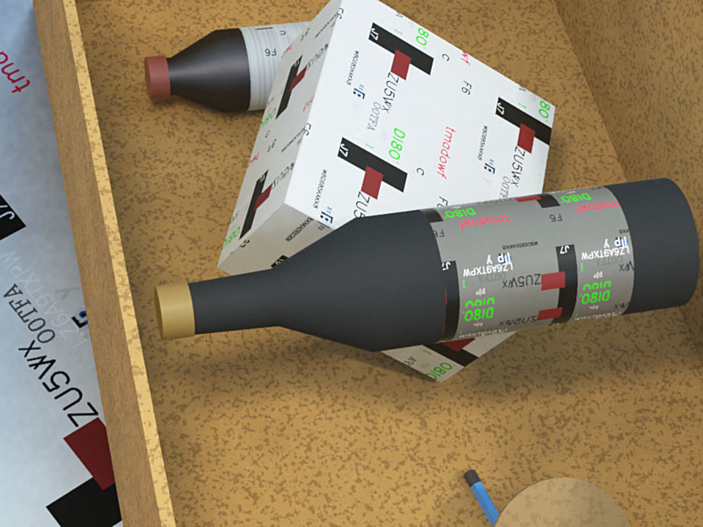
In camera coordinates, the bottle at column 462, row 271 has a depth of 85.9 cm.
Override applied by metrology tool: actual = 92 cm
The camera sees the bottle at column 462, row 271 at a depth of 92 cm.
